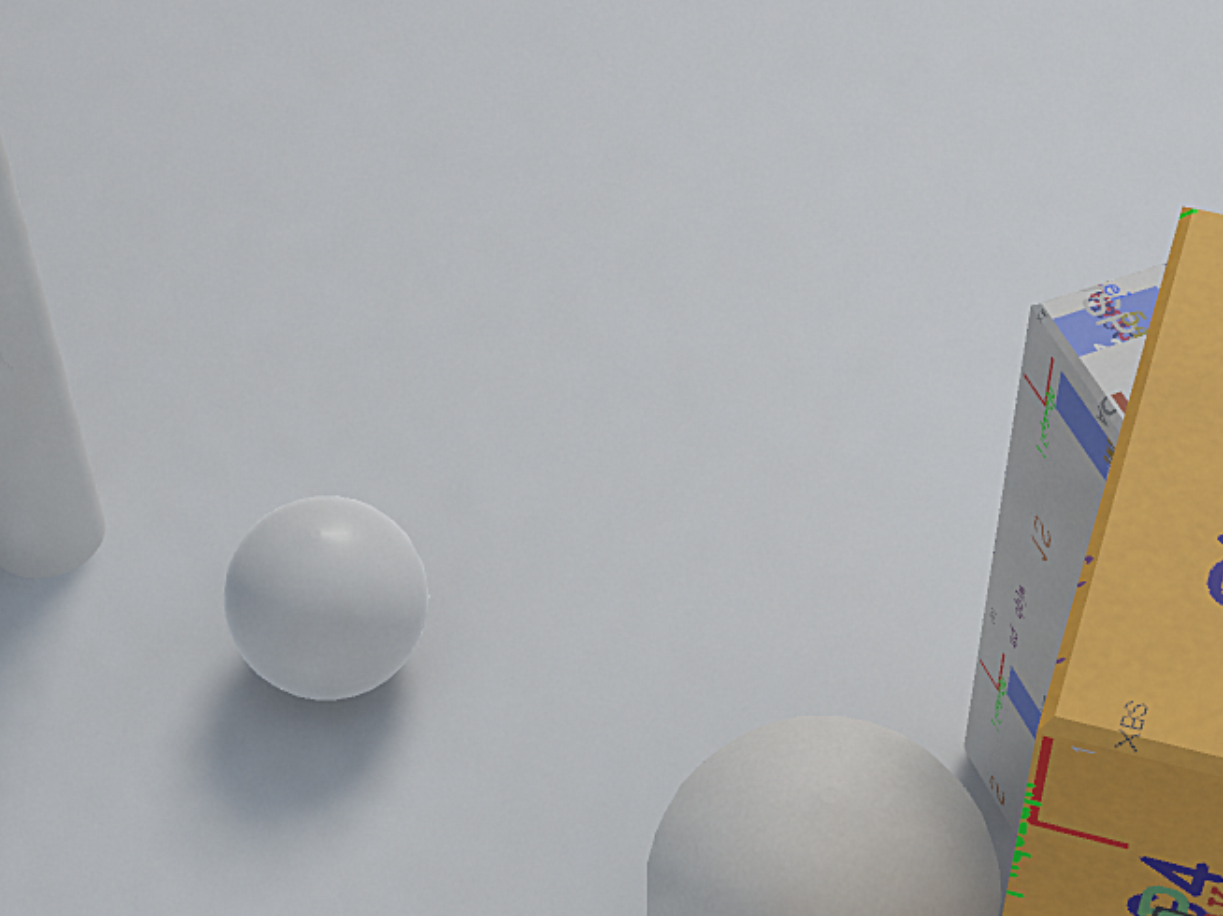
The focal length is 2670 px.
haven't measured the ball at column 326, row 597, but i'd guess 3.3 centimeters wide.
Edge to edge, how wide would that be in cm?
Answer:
The true width of the ball at column 326, row 597 is 2.7 cm.
